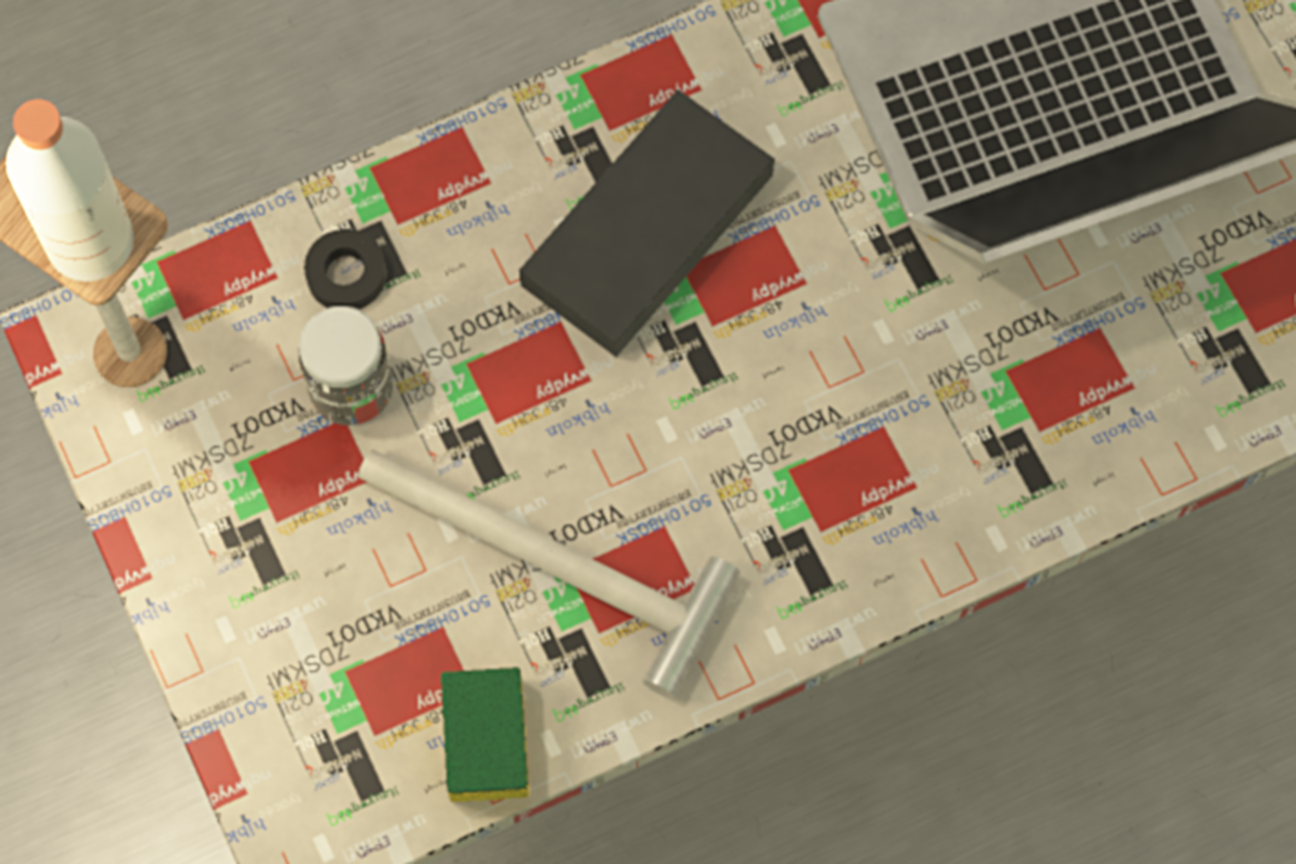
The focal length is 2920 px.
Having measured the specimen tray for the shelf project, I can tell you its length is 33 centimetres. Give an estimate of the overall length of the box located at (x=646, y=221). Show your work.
Depth ~ 230.2 cm
Edge pixels: (563, 318), (729, 126)
Size in pixels = sqrt((729 - 563)**2 + (318 - 126)**2) = 254 px
Actual size = depth * size in pixels / focal length = 230.2 * 254 / 2920 = 20.0 cm
